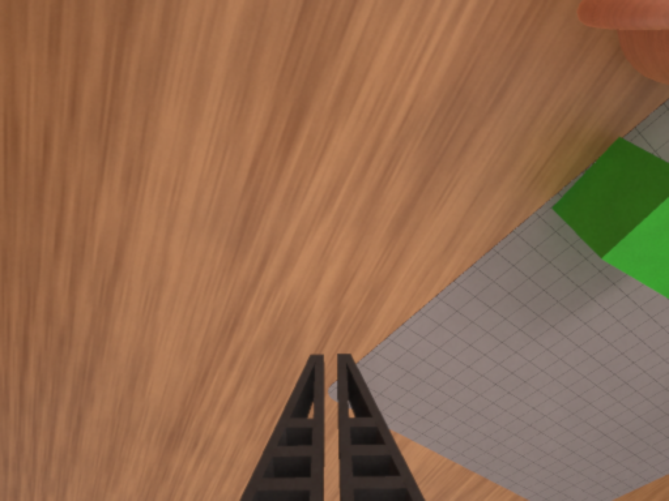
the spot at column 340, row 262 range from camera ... 26.3 cm
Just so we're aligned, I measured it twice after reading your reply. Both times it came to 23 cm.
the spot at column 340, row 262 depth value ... 23 cm
